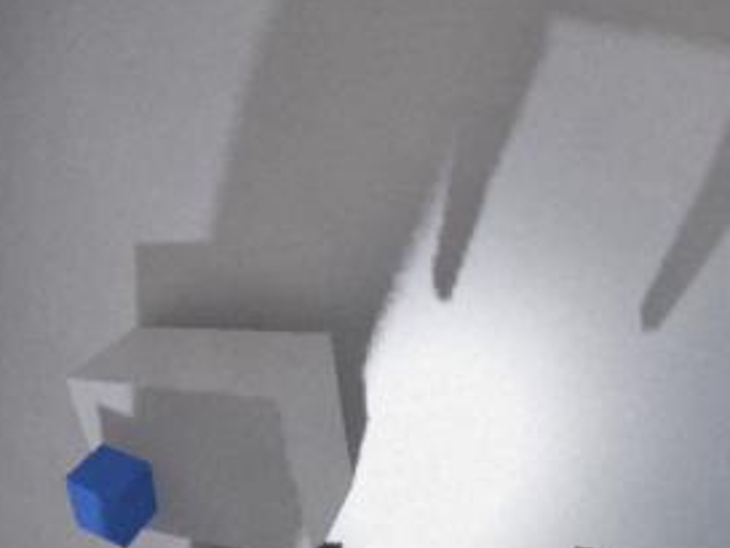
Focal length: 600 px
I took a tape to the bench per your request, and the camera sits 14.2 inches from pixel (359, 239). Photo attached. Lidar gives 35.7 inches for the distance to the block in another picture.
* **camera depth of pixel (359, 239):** 14.2 inches
